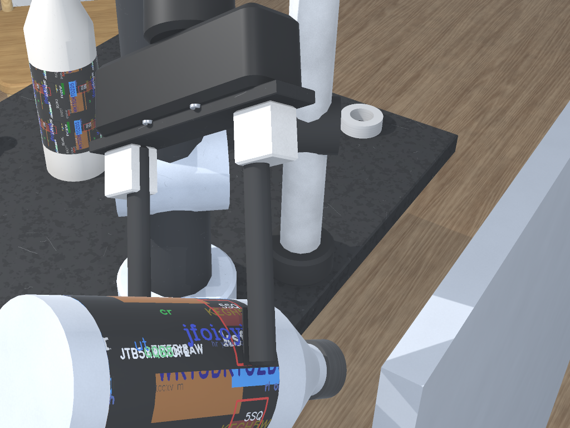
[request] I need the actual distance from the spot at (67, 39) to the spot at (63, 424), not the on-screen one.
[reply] ~704 millimeters
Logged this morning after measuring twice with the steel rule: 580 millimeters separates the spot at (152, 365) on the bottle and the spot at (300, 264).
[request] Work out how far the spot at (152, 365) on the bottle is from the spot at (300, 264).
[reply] 580 millimeters
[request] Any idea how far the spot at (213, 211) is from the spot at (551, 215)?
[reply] ~547 millimeters
